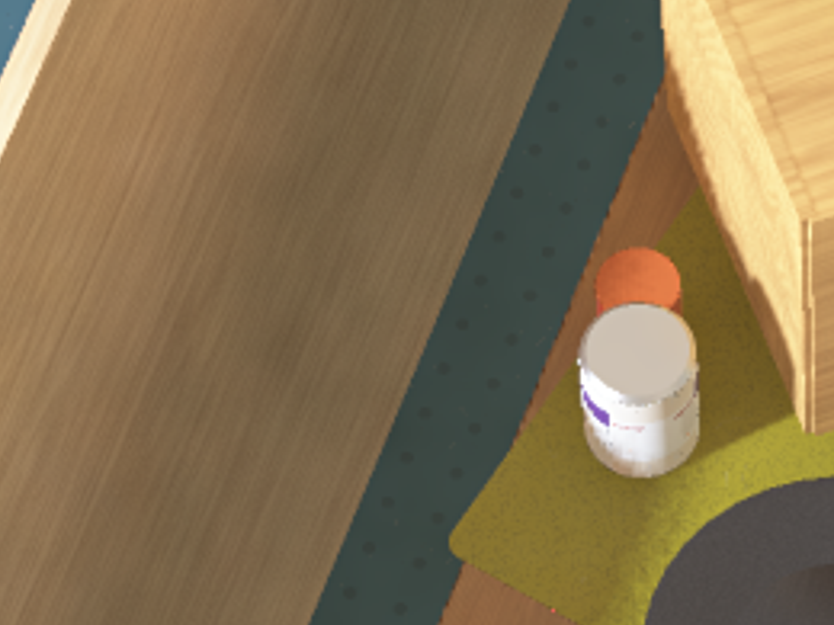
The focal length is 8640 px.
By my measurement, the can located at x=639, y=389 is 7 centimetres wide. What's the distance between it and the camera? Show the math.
True span = 7.0 cm (from the question)
Opposite edges: (582, 389), (697, 389)
Span in pixels = 697 - 582 = 115 px
Depth = focal length × true span / span in pixels = 8640 × 7.0 / 115 = 525.9 cm
